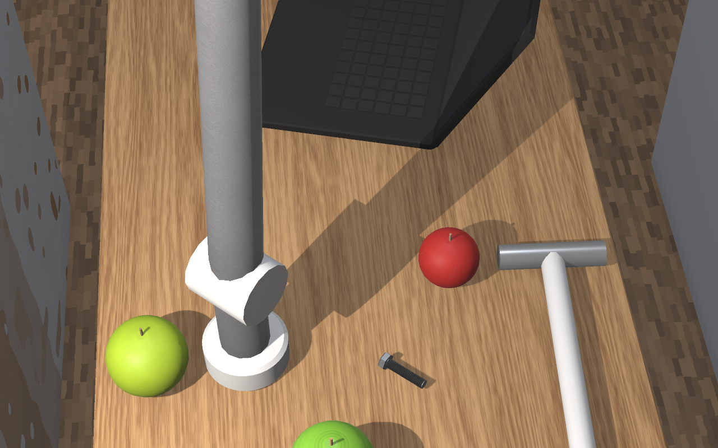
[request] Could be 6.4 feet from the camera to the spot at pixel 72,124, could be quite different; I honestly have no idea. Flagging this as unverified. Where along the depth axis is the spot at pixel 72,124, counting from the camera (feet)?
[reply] 8.2 feet
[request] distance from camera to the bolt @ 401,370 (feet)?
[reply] 4.4 feet
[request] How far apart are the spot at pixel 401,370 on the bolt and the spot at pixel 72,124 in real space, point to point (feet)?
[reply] 4.3 feet
